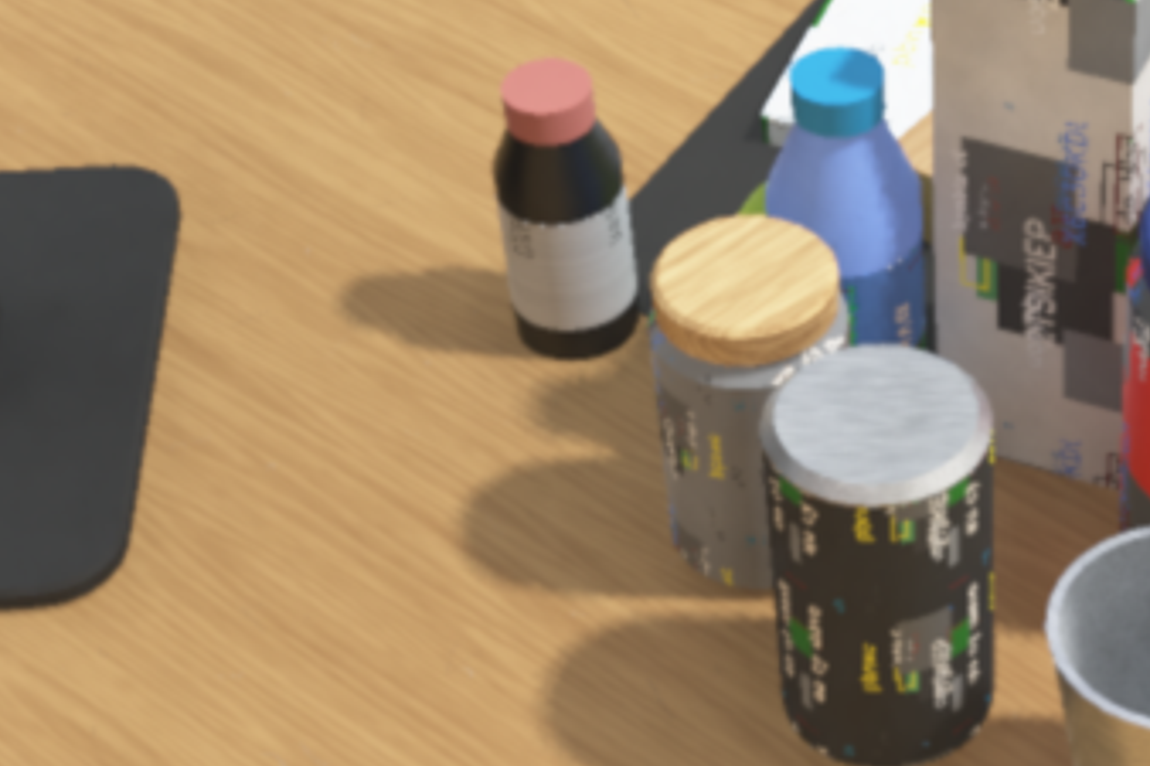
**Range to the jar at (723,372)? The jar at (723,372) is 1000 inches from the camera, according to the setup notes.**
1000 inches can't be right. It looks like about 35.8 inches.

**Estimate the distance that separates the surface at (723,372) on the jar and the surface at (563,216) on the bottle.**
5.2 inches

